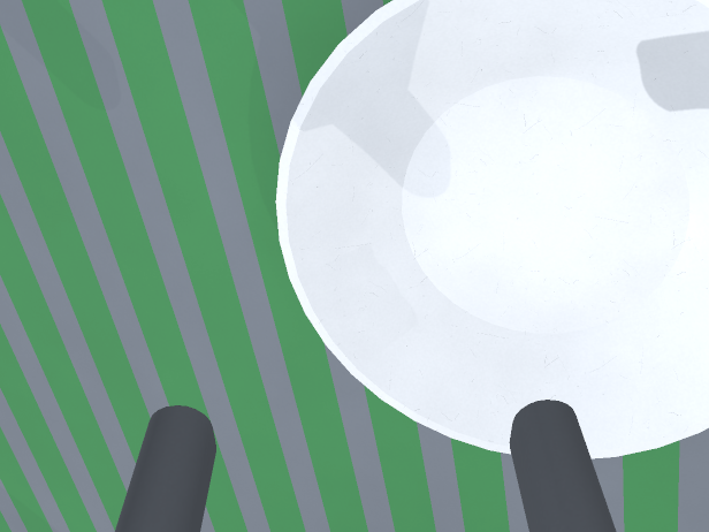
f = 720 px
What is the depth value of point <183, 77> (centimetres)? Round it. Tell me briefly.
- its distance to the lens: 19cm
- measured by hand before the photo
19cm.

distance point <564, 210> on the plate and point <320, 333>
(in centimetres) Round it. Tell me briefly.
7cm

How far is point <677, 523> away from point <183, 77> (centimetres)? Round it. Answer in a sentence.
I get 19cm.

